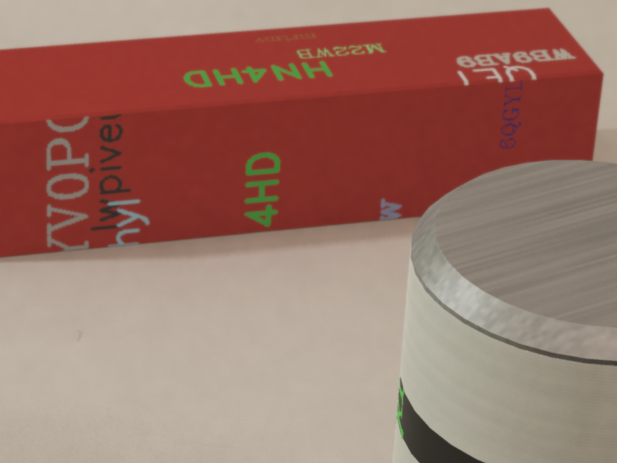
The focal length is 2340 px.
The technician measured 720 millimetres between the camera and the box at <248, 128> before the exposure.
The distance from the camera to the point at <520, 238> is 472 millimetres.
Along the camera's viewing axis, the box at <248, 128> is 720 millimetres out.
